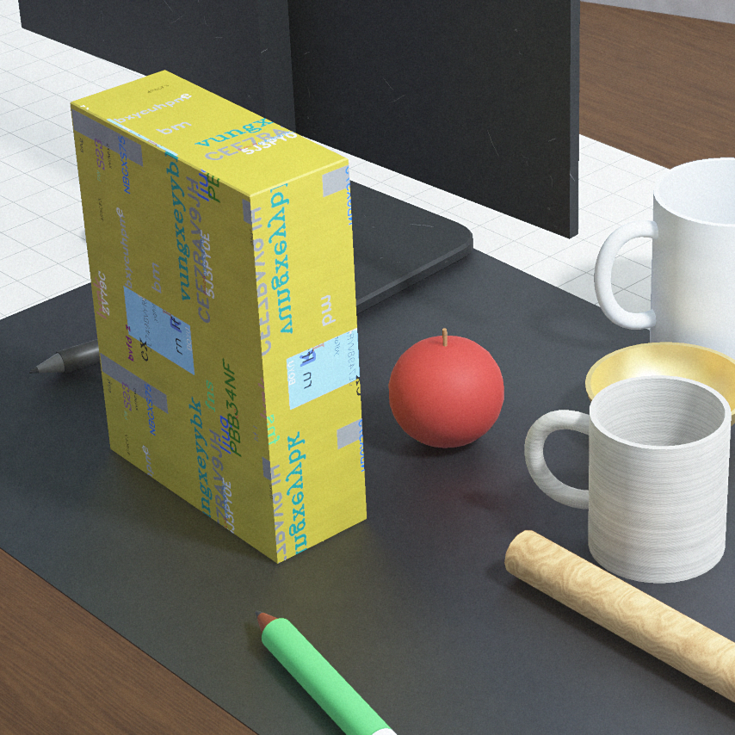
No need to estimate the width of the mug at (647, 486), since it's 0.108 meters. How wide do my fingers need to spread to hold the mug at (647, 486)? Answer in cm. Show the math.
Actual span = 10.8 cm (from the question)
There's nothing to calculate: the width is 10.8 cm.
